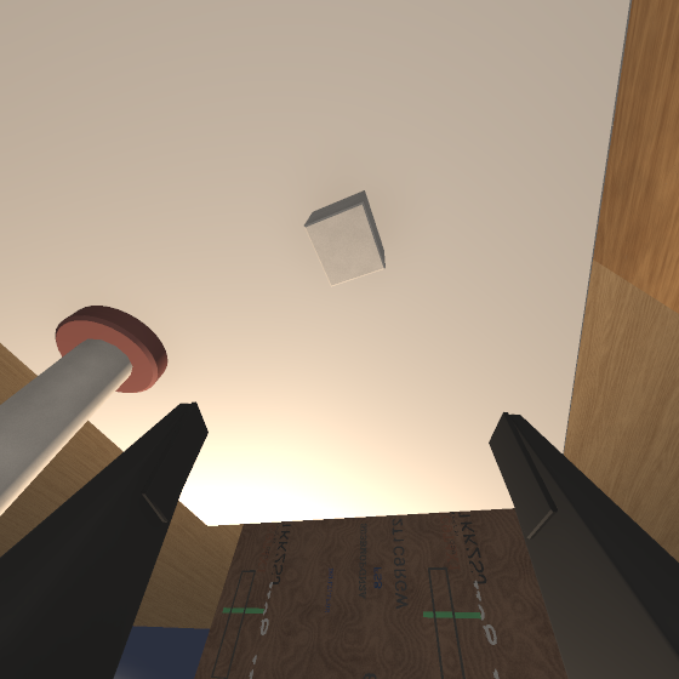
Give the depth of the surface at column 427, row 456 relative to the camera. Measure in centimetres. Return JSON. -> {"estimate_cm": 35.1}
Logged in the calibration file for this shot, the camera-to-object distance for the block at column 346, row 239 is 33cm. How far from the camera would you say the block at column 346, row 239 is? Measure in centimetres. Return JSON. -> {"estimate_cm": 33}
